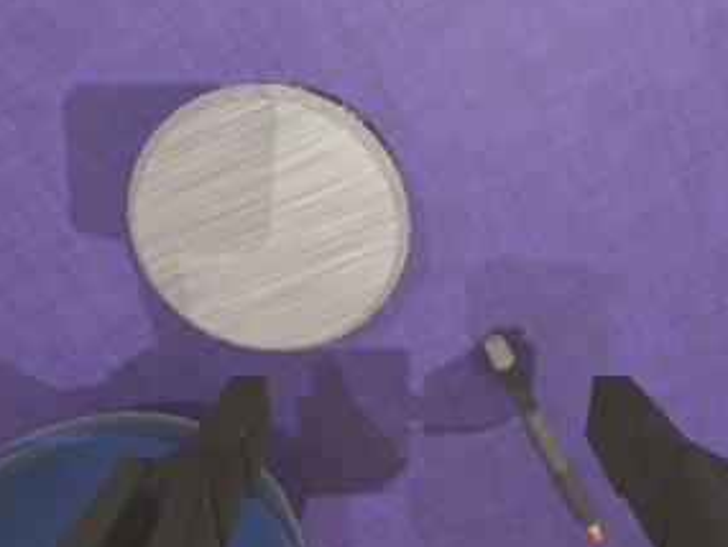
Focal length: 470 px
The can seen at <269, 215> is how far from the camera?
5.4 inches.
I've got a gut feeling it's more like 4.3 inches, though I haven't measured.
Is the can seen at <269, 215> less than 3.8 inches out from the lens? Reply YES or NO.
NO.
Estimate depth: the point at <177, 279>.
5.7 inches.
